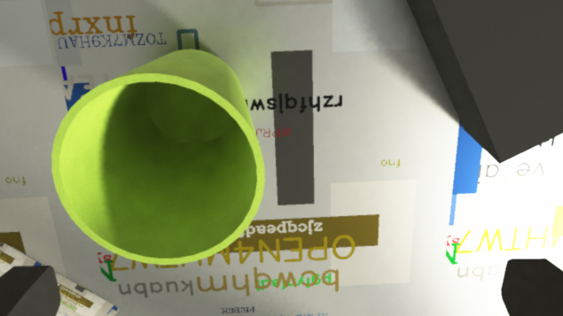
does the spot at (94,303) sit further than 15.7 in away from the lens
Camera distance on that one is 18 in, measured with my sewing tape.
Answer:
Yes.
